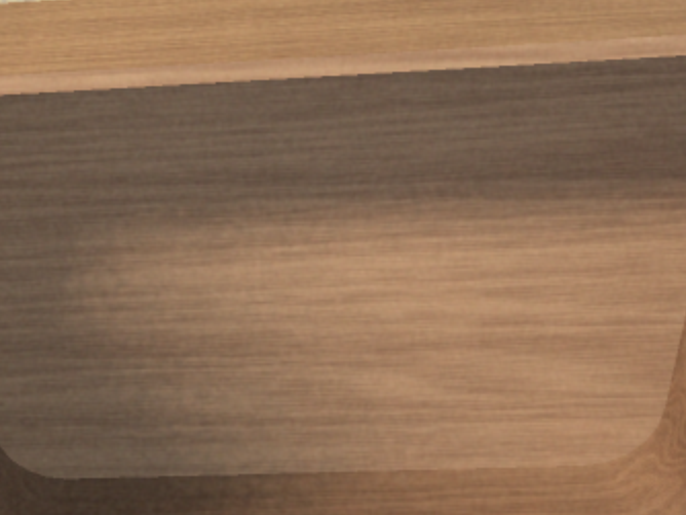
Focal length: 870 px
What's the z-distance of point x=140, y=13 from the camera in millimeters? 190
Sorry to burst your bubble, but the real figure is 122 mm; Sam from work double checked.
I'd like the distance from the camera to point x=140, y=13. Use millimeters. 122
